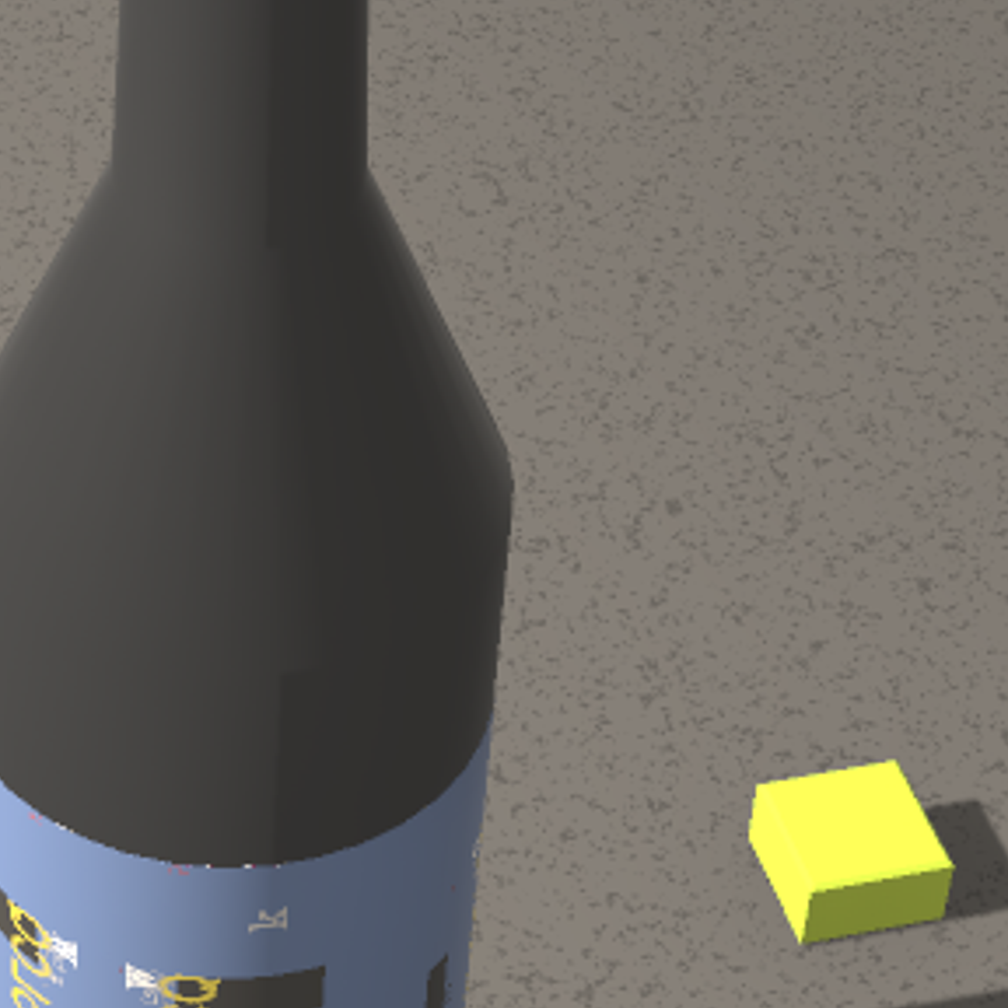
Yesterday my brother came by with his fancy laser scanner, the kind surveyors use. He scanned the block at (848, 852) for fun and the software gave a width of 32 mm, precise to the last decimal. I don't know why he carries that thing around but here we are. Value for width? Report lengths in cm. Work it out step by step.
Actual size = 3.2 cm (as stated)
Answer: 3.2 cm
